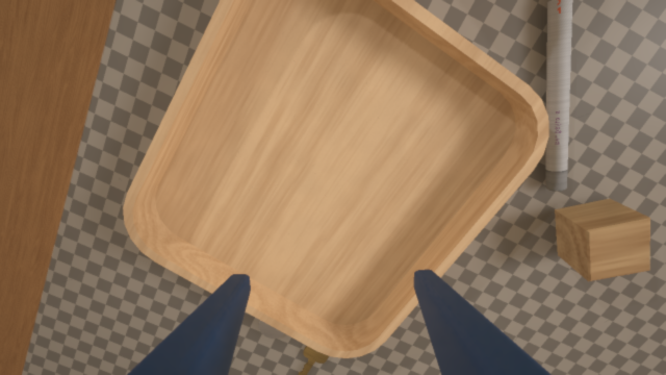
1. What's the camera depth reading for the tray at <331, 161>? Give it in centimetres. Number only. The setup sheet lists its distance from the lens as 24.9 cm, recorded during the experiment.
24.9
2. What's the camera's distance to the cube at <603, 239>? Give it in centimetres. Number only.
22.1
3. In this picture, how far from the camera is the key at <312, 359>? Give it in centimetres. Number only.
30.2
